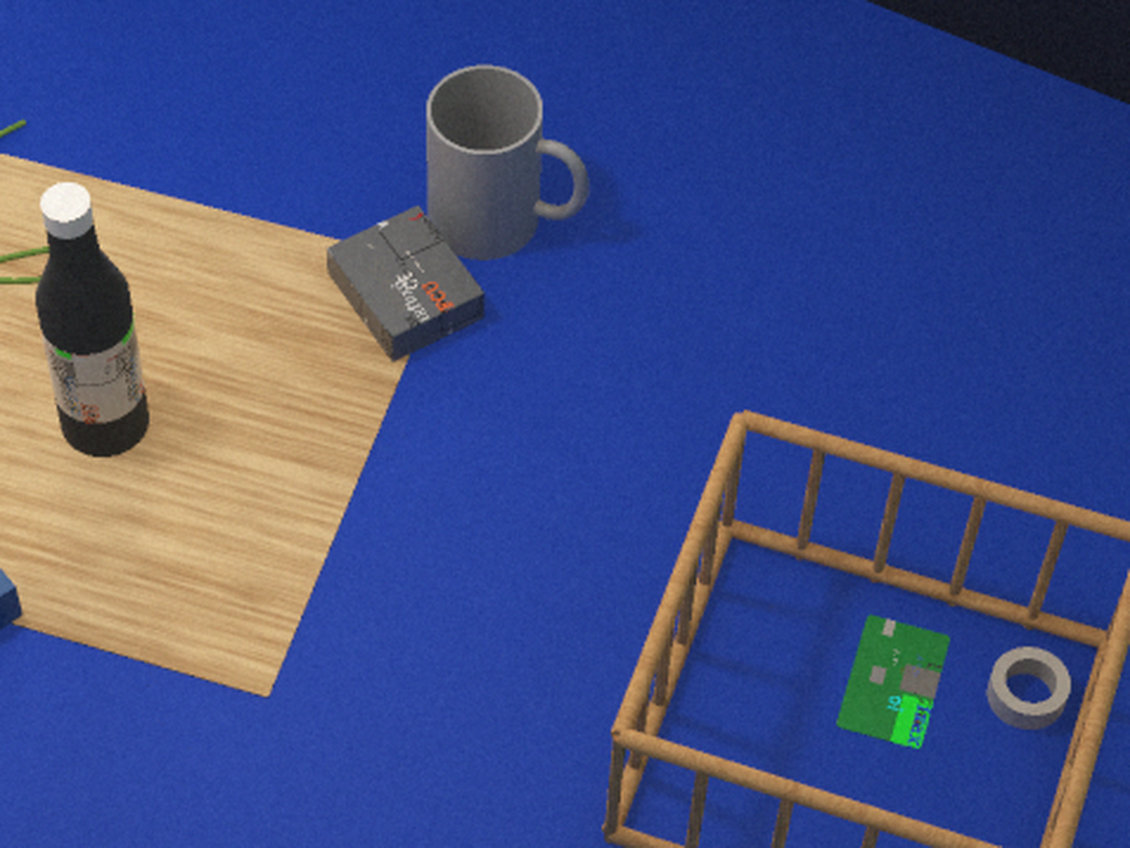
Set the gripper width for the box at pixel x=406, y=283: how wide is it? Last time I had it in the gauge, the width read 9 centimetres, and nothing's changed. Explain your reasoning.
Physical size ≈ 9.0 cm (as stated)
No estimate is needed, so the answer is 9.0 cm.
